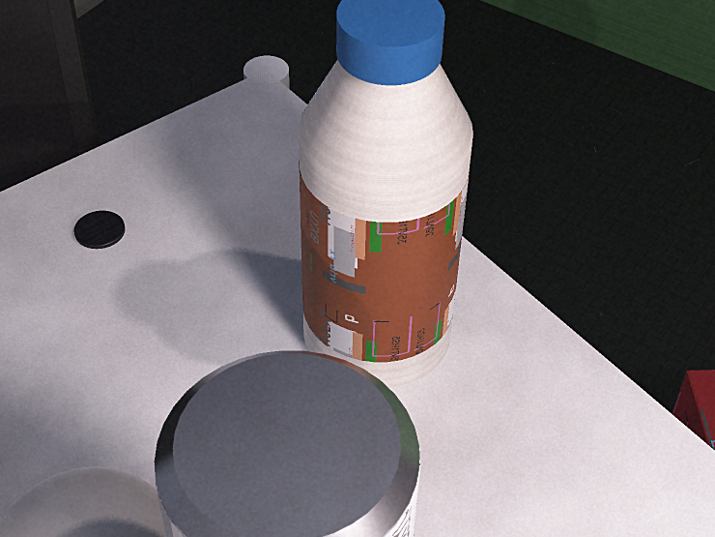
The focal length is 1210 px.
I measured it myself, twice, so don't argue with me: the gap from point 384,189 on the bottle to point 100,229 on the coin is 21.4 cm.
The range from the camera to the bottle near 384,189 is 47 cm.
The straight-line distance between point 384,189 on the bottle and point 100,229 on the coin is 21.4 cm.
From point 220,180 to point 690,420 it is 40.2 cm.
